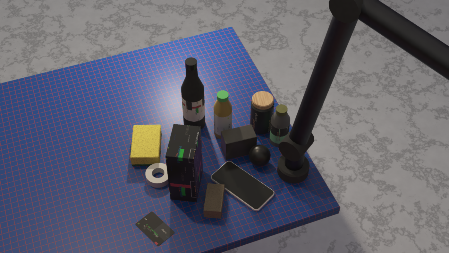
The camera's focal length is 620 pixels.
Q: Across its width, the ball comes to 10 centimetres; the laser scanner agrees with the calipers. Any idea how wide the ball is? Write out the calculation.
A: Physical size = 10.0 cm (given)
No estimate is needed, so the answer is 10.0 cm.
